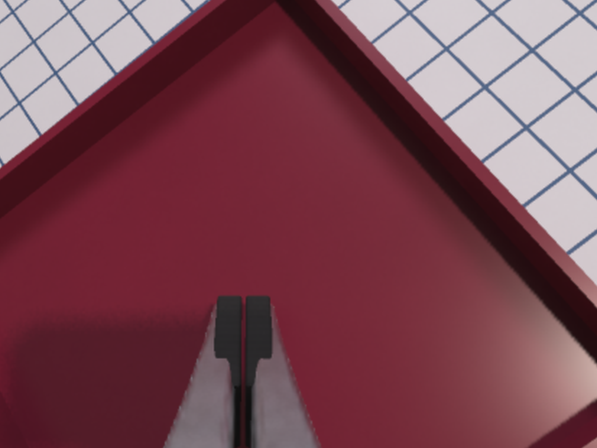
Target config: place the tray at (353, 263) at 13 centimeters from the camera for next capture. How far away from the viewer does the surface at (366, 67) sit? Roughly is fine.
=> About 16 centimeters.
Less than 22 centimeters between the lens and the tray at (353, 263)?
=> Yes.
